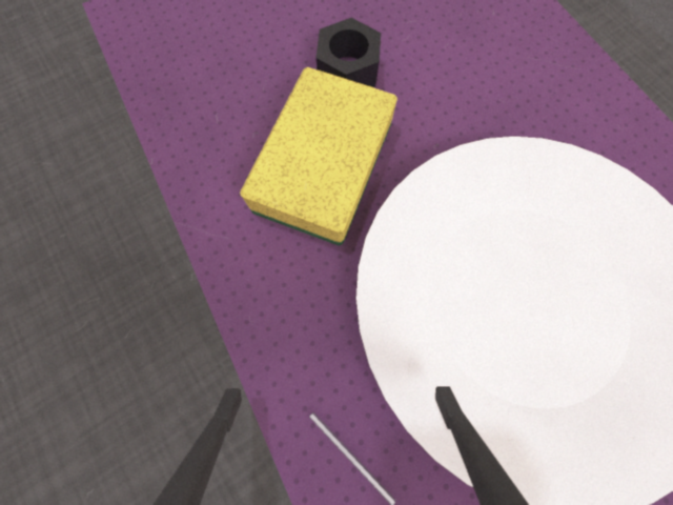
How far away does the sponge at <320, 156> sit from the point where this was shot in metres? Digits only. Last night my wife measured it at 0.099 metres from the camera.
0.099

